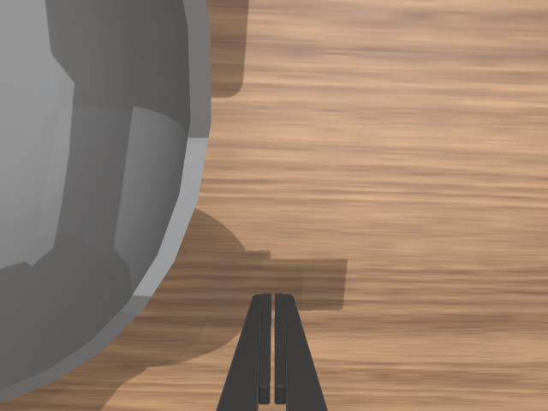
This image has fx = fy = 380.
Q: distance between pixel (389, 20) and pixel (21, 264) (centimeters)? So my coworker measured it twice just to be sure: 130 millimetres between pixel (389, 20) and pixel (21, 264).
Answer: 13 cm
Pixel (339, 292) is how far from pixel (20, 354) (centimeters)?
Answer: 10.5 cm
